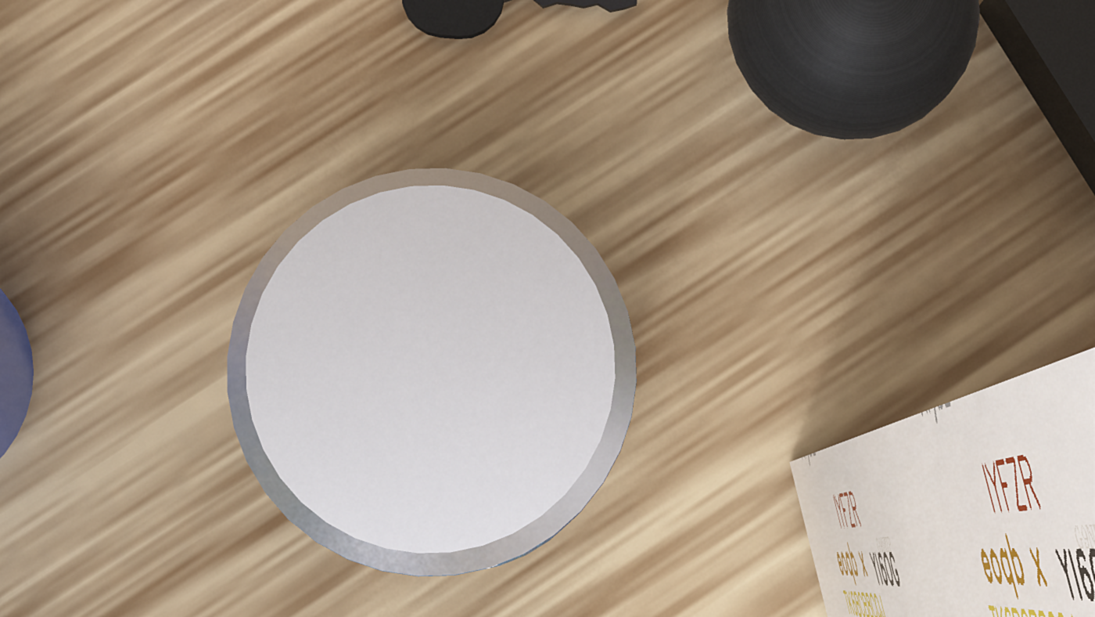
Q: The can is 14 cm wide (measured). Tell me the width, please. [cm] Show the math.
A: Actual size ≈ 14.0 cm (your figure)
There's nothing to calculate: the width is 14.0 cm.
